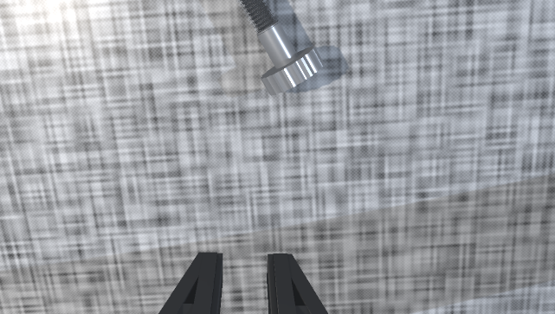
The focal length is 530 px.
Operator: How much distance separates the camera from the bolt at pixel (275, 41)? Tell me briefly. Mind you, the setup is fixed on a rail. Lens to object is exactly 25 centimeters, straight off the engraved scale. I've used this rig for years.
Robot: 25 centimeters, going by the figure you gave.
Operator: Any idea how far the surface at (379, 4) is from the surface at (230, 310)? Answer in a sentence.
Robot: I get 19.2 centimeters.
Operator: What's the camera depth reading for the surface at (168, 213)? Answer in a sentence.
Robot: The camera is 29.7 centimeters from the surface at (168, 213).
